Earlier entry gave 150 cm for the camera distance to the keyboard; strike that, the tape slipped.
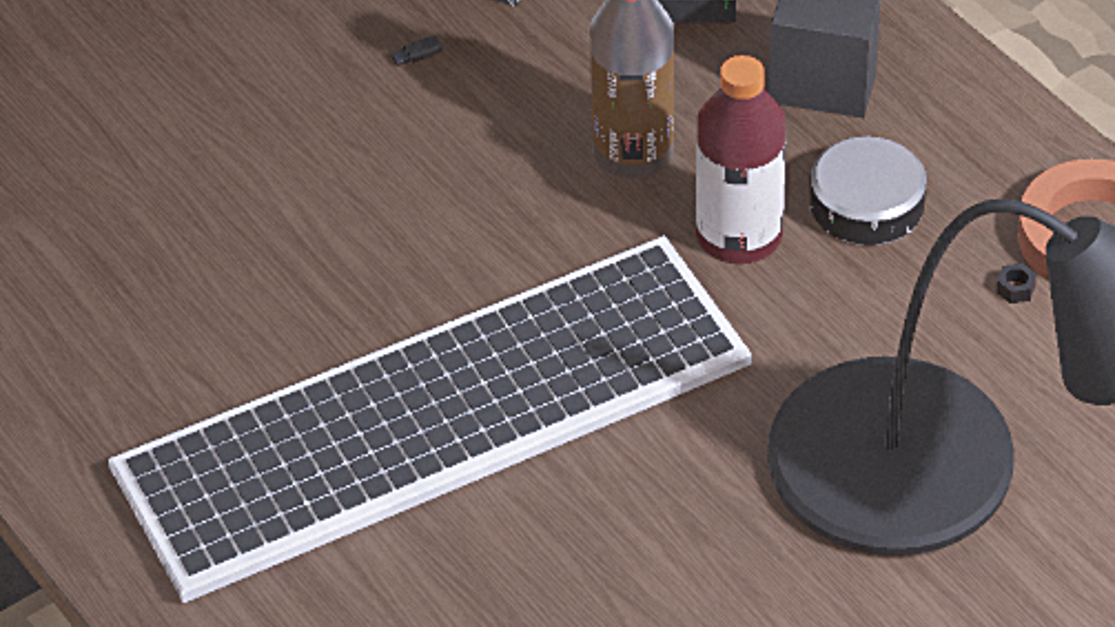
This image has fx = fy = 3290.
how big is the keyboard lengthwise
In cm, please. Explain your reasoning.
Distance from the camera ~ 228.7 cm
Opposite edges: (146, 531), (706, 295)
Size in the image = sqrt((706 - 146)**2 + (531 - 295)**2) = 608 px
Physical size = distance from the camera * size in the image / focal length = 228.7 * 608 / 3290 = 42.3 cm
